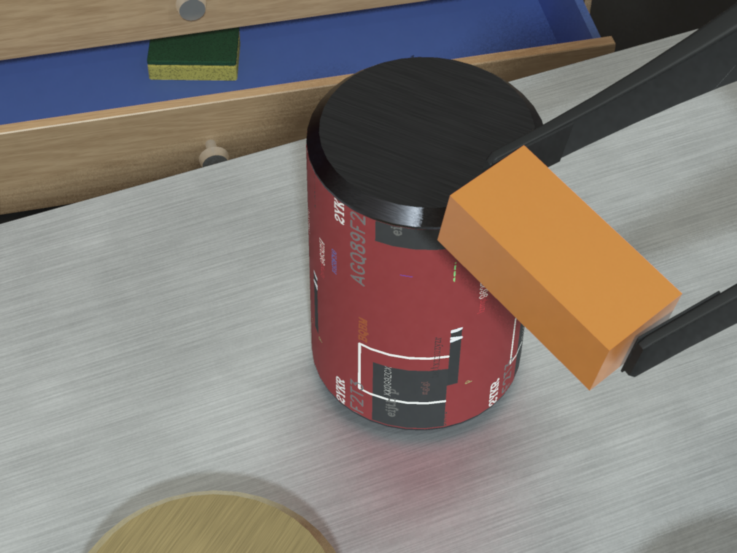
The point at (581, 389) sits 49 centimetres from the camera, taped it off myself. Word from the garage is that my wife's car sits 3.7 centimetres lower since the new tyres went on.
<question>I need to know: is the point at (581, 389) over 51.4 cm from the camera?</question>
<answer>no</answer>
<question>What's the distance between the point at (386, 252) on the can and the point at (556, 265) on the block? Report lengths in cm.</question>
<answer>9.5 cm</answer>
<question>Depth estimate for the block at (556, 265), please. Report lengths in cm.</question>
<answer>33 cm</answer>
